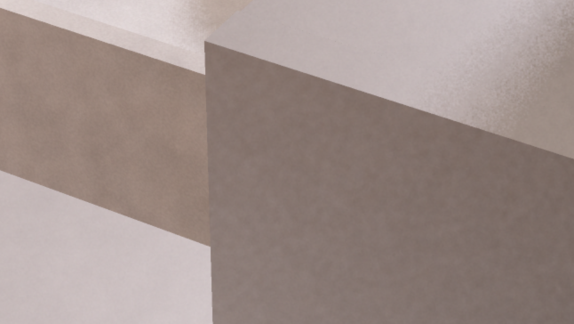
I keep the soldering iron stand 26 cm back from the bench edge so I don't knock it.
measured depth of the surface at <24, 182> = 247 cm
